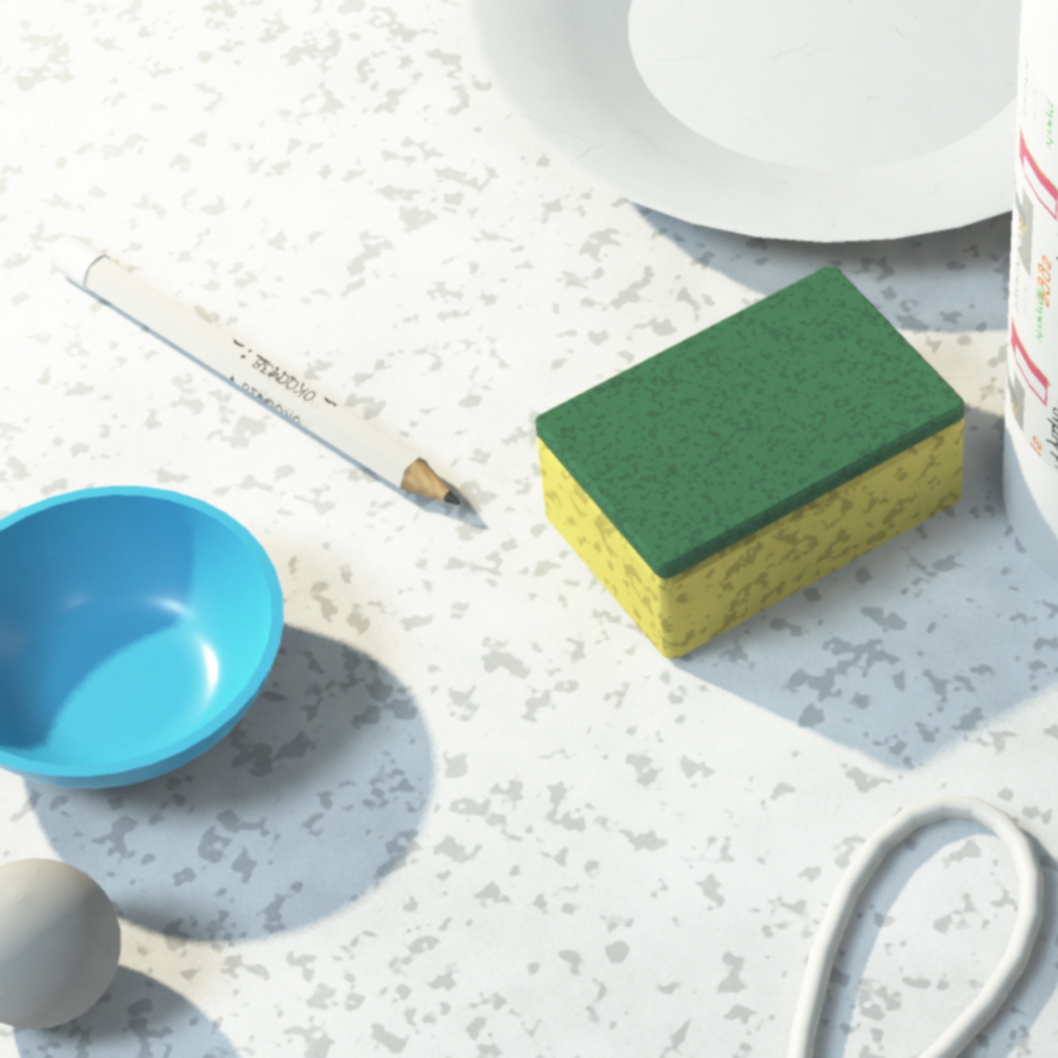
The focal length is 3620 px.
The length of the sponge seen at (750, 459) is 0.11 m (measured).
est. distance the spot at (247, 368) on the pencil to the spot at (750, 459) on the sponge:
0.163 m.
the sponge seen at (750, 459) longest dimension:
0.11 m.
